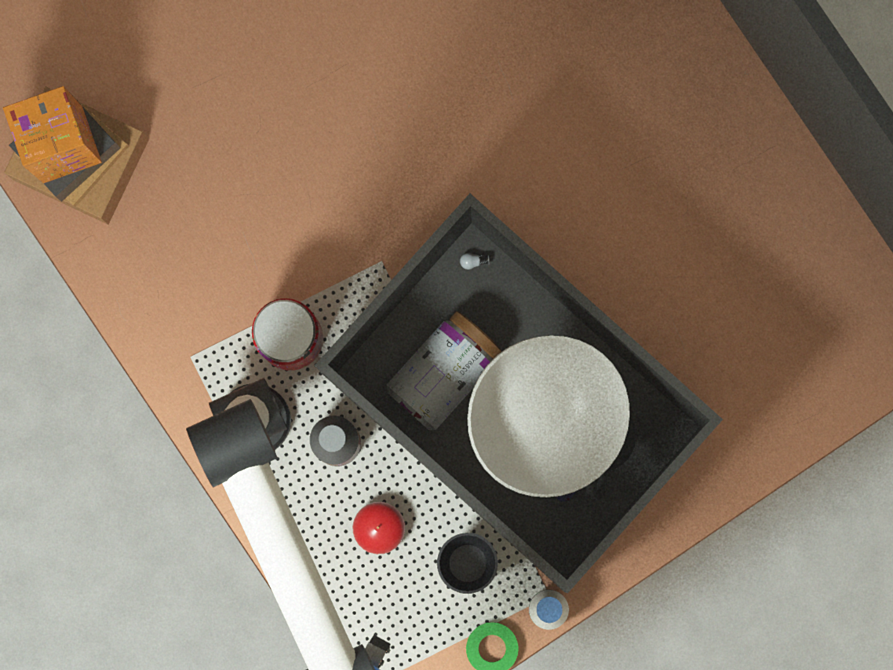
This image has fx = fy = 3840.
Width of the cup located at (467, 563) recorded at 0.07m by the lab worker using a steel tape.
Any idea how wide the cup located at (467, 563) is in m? 0.07 m.
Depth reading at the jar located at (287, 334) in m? 4.38 m.
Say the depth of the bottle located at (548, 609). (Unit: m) 4.41 m.
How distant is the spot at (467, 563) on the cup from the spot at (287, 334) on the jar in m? 0.36 m.
